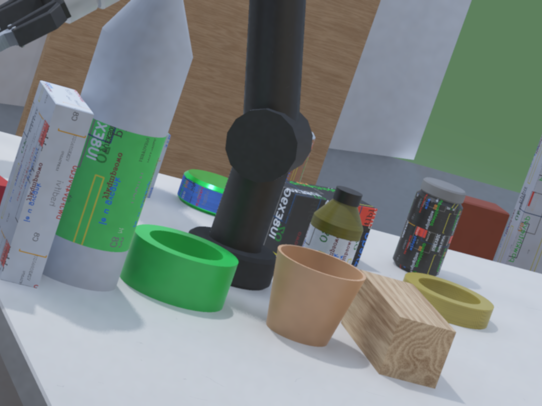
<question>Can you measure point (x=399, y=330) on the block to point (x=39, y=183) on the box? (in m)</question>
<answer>Estimated: 0.38 m.</answer>
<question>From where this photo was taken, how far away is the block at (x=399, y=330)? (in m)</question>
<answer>Looks like 1.78 m.</answer>
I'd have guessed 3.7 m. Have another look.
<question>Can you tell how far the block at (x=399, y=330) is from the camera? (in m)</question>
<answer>Its depth is about 1.78 m.</answer>
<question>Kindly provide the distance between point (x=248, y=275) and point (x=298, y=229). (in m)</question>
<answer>Around 0.22 m.</answer>
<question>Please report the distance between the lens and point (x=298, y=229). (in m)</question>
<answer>Roughly 2.14 m.</answer>
